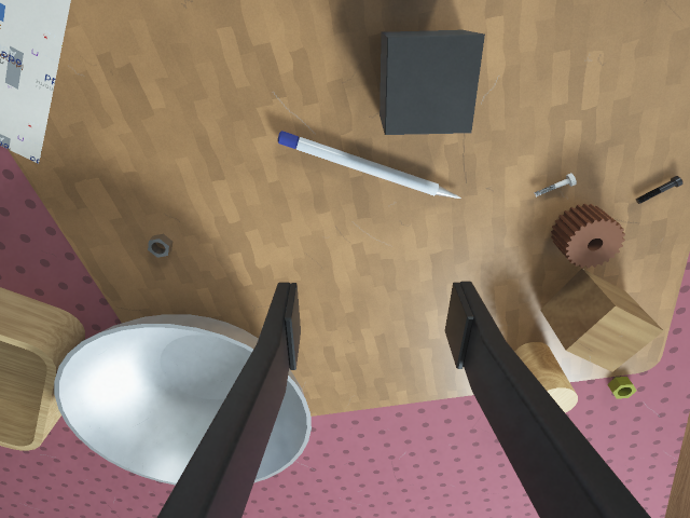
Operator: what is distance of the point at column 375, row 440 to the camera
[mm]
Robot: 375 mm
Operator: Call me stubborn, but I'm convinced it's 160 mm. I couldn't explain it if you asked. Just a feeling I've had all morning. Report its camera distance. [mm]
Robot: 375 mm
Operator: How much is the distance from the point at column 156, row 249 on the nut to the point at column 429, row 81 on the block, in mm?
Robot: 196 mm
